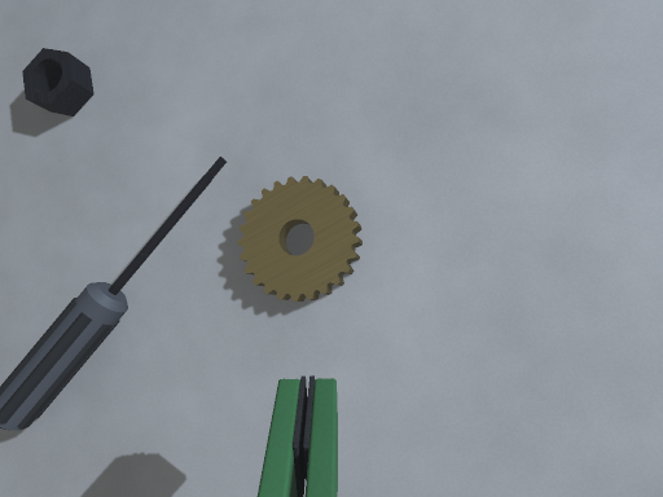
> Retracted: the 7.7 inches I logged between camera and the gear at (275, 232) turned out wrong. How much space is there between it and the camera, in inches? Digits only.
6.6
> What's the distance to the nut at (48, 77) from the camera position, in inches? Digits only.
8.2
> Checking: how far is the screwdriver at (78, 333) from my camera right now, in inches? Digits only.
6.8
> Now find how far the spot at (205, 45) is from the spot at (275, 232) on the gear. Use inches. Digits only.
3.9
